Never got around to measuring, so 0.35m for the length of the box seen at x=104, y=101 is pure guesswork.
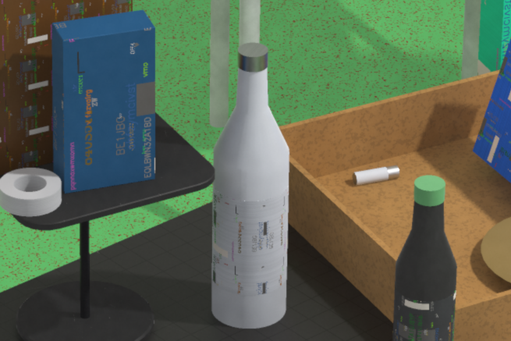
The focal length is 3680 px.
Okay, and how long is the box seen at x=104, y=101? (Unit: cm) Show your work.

Distance from the camera ≈ 355.6 cm
Edges: (103, 15), (105, 186)
Span in pixels = sqrt((105 - 103)^2 + (186 - 15)^2) = 171 px
Real span = distance from the camera * span in pixels / focal length = 355.6 * 171 / 3680 = 16.5 cm
